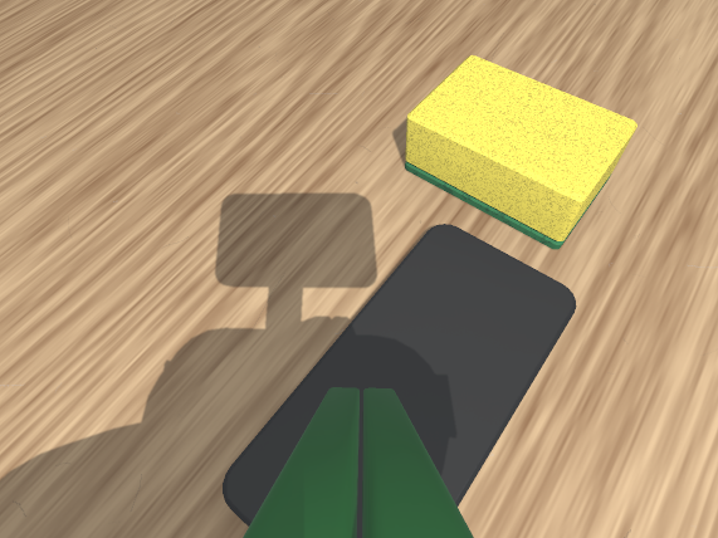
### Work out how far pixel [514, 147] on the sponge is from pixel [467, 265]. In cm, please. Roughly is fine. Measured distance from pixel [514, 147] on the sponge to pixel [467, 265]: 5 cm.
5 cm

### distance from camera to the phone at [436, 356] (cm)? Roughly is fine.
18 cm

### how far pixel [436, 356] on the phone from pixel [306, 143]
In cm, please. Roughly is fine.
13 cm

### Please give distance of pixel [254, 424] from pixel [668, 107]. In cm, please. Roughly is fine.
25 cm

